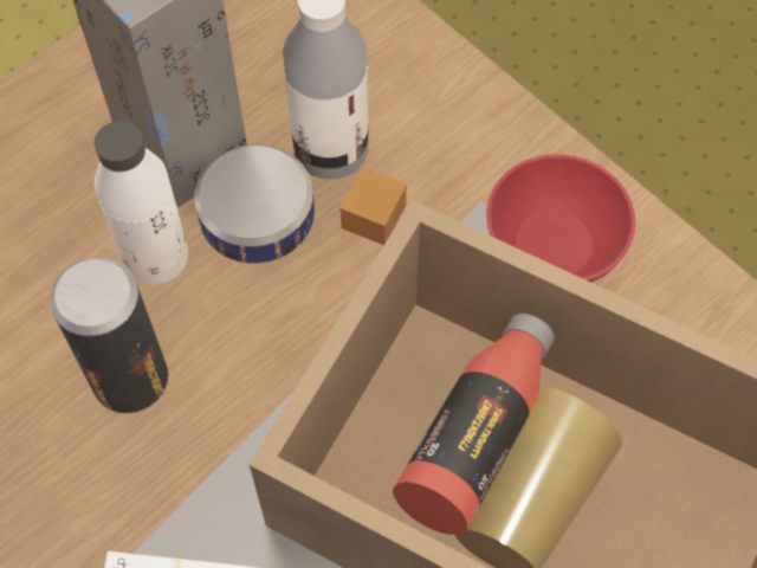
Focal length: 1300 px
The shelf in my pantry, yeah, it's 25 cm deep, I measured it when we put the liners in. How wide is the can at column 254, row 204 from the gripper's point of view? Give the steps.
Distance from the camera ≈ 92.2 cm
Endpoints: (196, 212), (312, 195)
Span in the image = √((312 − 196)² + (212 − 195)²) = 117 px
True span = distance from the camera × span in the image / focal length = 92.2 × 117 / 1300 = 8.3 cm
